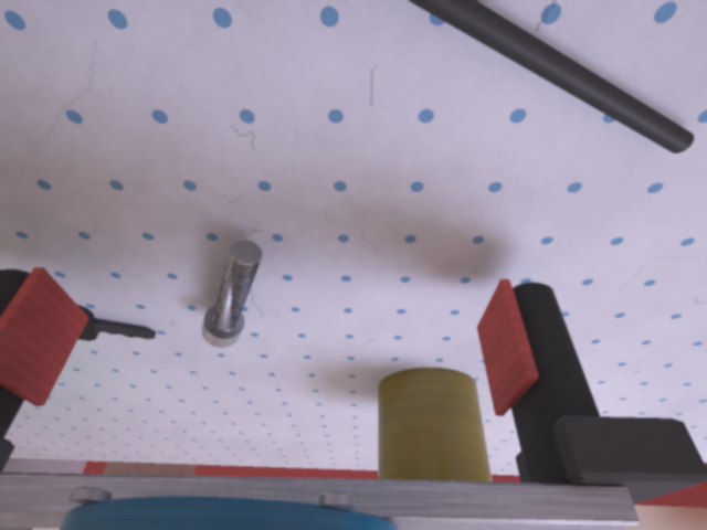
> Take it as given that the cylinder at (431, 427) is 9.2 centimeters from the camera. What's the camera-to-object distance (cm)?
9.2 centimeters.
